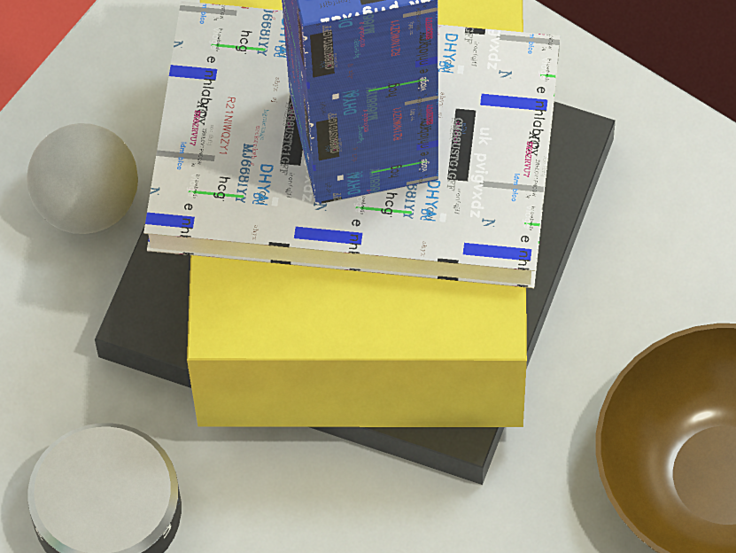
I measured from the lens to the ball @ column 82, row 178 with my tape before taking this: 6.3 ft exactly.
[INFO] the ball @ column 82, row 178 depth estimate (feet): 6.3
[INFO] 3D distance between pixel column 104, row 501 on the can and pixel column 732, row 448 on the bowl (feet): 1.1
